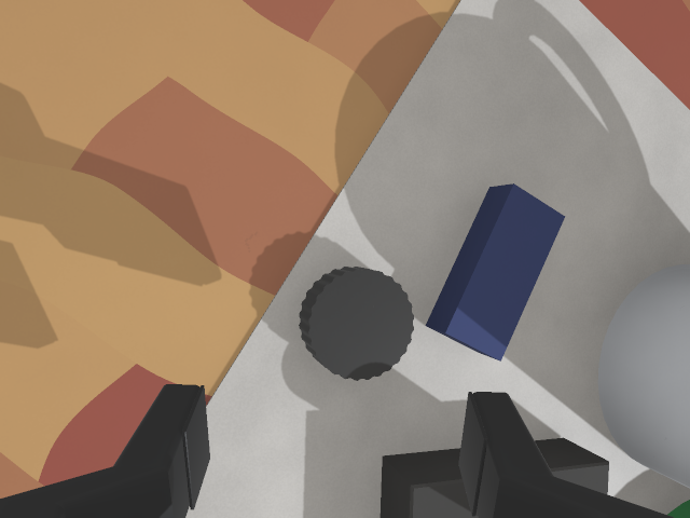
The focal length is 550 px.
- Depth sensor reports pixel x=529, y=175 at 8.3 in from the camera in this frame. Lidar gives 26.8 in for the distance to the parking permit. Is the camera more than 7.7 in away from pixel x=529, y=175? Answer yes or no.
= Yes.
